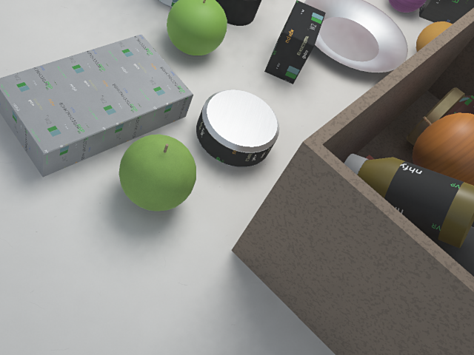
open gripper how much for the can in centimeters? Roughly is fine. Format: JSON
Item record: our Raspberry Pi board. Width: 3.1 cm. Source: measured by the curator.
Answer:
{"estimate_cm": 8}
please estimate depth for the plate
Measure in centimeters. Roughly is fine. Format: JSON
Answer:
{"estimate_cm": 75}
